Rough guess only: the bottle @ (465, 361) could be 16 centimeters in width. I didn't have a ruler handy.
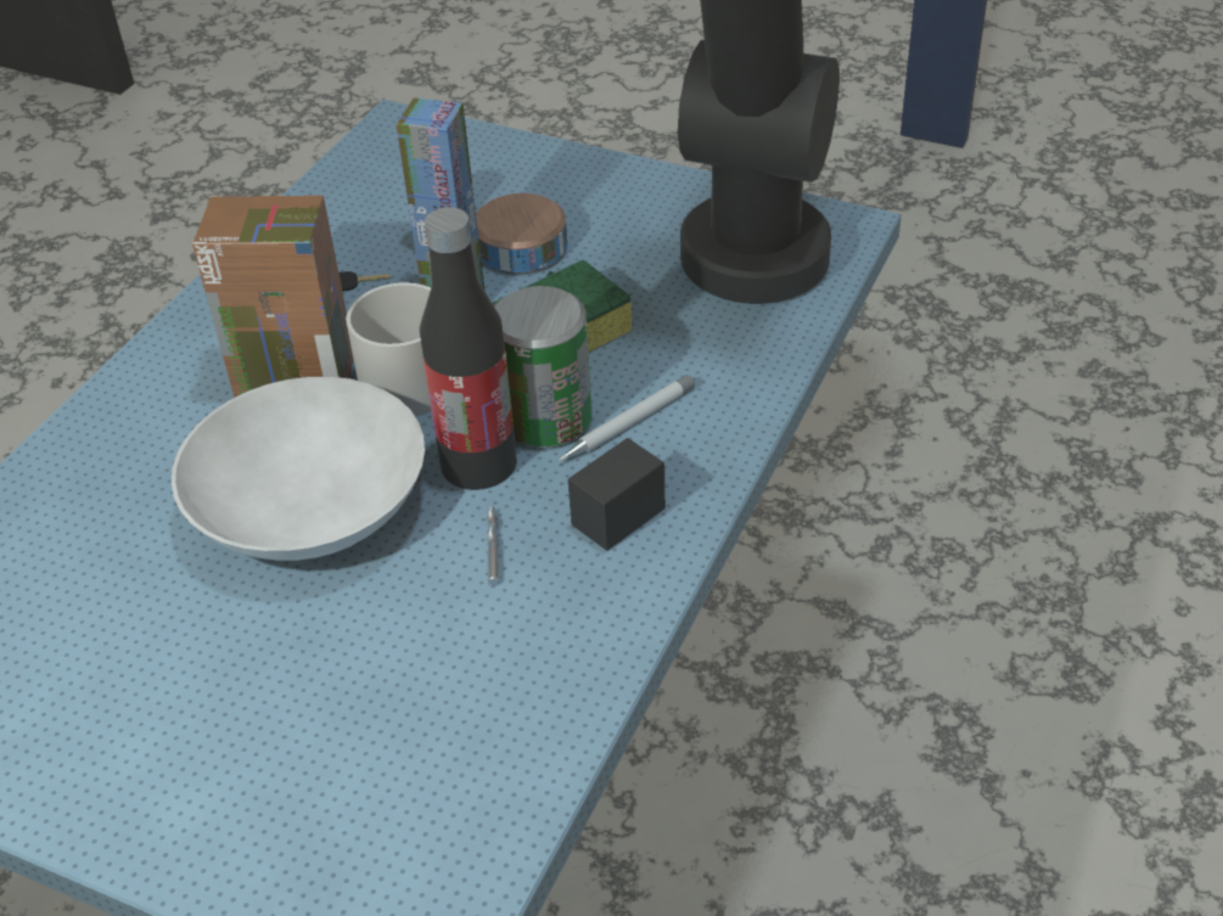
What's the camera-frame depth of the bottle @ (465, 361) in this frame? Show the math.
Physical span ≈ 5.8 cm
Opposite edges: (422, 353), (503, 343)
Span in the image = √((503 − 422)² + (353 − 343)²) = 82 px
Focal length ≈ 1550 px
Distance from the camera = focal length × physical span ÷ span in the image = 1550 × 5.8 ÷ 82 = 109.6 cm
